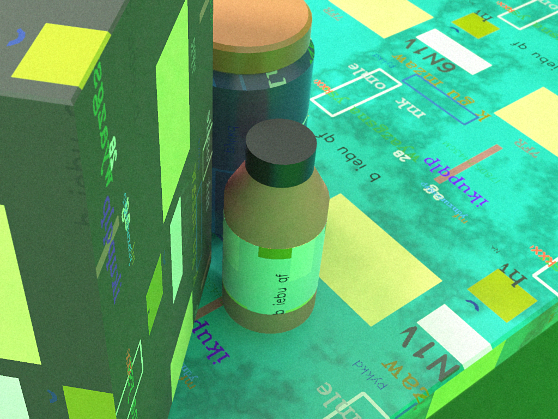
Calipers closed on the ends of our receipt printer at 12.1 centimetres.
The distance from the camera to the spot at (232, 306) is 40.4 centimetres.
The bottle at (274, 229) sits 35.6 centimetres from the camera.
